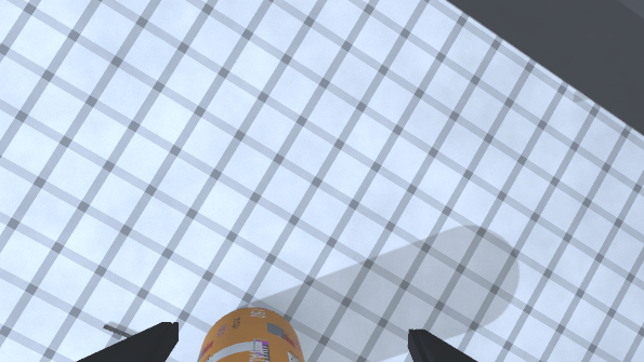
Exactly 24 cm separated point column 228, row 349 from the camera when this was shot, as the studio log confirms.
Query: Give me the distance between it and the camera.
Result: 24 cm from the camera.
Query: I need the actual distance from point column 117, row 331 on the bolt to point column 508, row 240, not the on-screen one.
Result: 27.5 cm
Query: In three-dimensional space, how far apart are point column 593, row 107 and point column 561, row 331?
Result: I get 16.8 cm.
